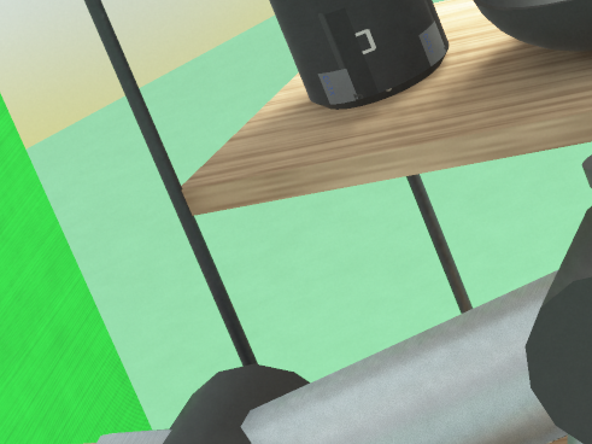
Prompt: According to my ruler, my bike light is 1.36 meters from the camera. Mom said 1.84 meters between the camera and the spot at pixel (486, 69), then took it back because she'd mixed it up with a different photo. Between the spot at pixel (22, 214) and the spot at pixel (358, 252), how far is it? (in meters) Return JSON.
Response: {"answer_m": 1.67}

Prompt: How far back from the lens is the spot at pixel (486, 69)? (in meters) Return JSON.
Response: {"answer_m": 1.52}

